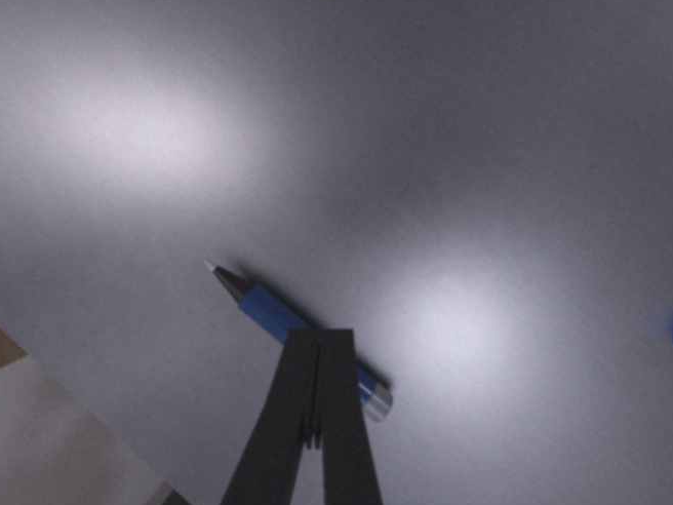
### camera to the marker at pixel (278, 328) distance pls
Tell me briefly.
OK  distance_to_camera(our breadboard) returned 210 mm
Estimated at 166 mm.

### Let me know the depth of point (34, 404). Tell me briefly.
That's 471 mm.

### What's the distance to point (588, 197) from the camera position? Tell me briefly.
Somewhere near 119 mm.

